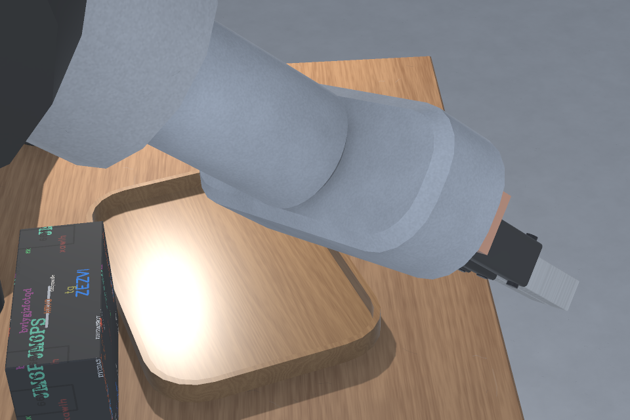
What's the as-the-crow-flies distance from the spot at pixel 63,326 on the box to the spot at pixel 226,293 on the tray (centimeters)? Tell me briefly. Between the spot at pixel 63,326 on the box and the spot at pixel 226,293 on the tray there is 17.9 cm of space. Using the given value, 17.9 centimeters.
